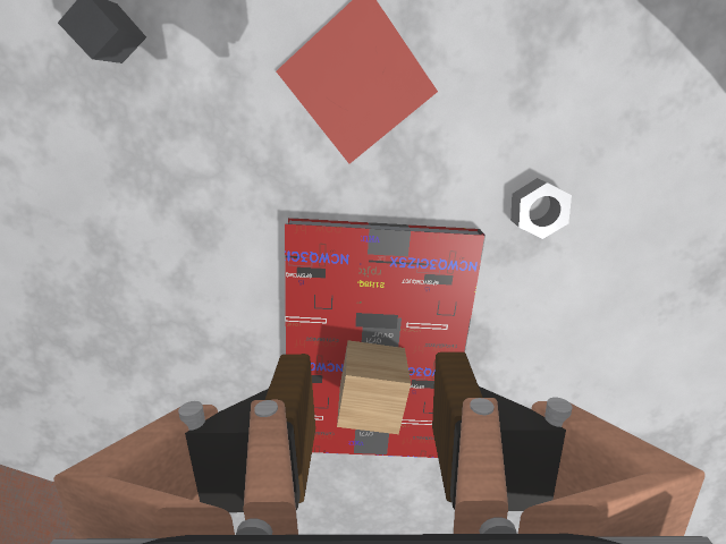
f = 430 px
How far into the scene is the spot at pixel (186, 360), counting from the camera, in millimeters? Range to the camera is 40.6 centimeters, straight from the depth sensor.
406
